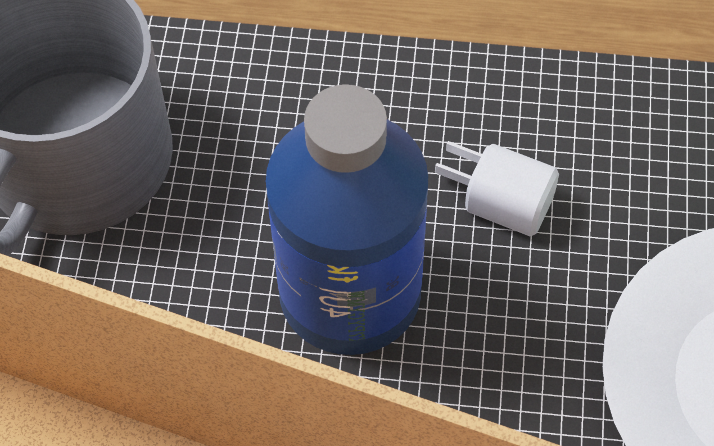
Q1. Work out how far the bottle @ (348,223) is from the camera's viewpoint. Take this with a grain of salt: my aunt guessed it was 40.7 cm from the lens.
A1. About 56.7 cm.

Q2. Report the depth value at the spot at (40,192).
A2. It's 65.5 cm away.

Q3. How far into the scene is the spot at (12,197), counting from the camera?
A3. Depth: 66.7 cm.

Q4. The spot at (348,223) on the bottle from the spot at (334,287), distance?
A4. About 4.2 cm apart.

